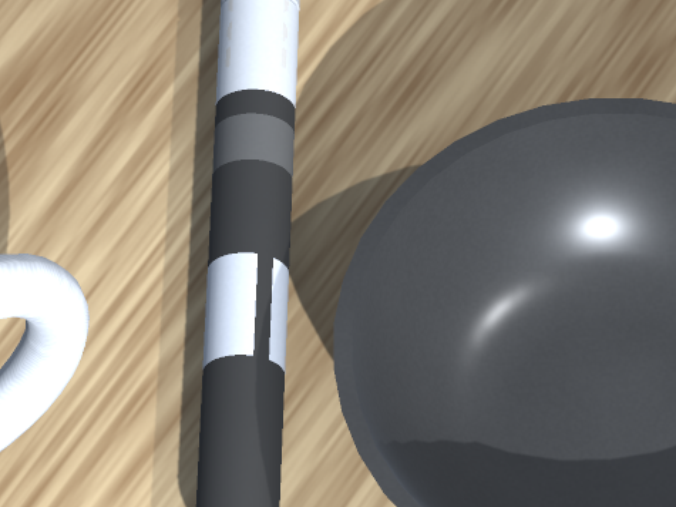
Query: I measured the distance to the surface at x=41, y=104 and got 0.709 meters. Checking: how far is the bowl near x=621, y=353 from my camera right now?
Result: Approximately 0.681 meters
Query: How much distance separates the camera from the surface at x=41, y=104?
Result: 0.709 meters
